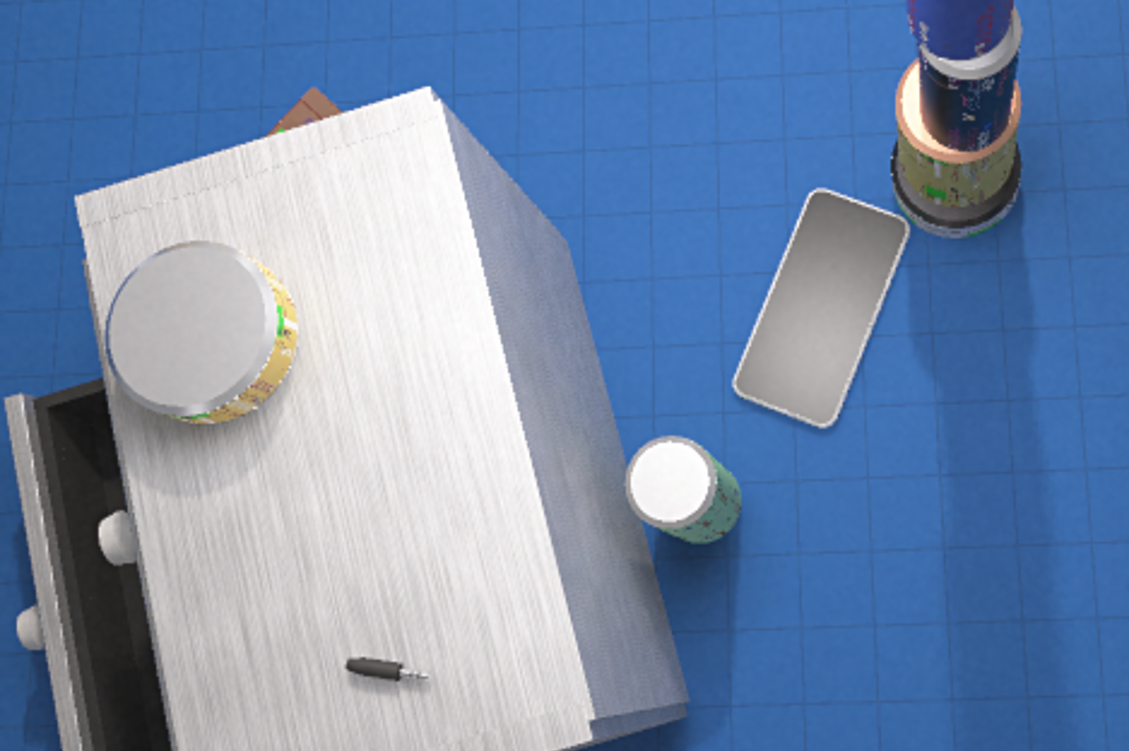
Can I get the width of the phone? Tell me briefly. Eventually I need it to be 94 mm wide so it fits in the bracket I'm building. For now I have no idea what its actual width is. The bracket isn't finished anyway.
Maybe 73 mm.
